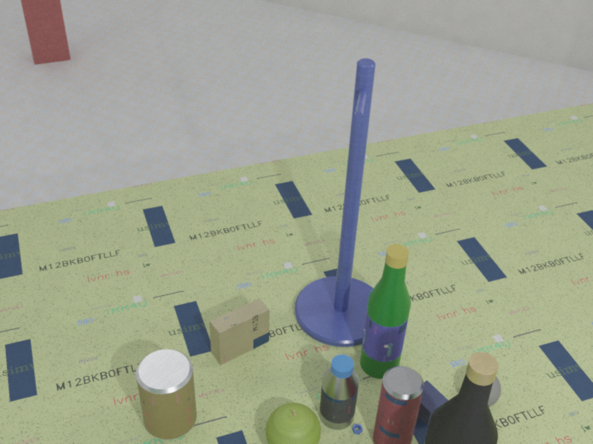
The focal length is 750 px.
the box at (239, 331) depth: 43.5 in.
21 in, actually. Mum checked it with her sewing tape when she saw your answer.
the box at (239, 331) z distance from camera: 21 in.
